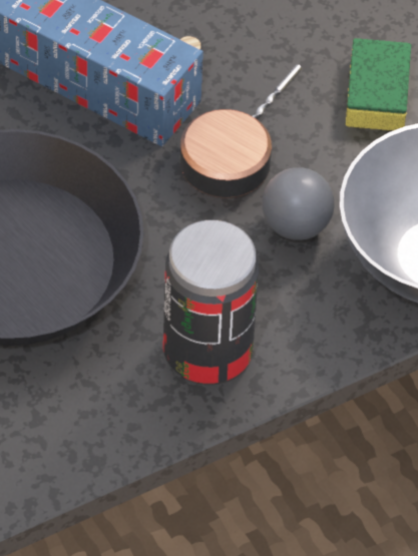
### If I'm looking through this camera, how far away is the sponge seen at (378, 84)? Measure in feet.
Relative to the camera, the sponge seen at (378, 84) sits at a depth of 9.6 ft.

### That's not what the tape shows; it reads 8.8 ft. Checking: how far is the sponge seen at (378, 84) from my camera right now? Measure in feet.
Along the camera's viewing axis, the sponge seen at (378, 84) is 8.8 ft out.

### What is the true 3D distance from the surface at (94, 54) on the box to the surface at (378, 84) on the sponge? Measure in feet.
As the crow flies, the surface at (94, 54) on the box to the surface at (378, 84) on the sponge is 0.8 ft.

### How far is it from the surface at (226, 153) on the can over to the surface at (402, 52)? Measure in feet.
The vector from the surface at (226, 153) on the can to the surface at (402, 52) has a length of 0.6 ft.

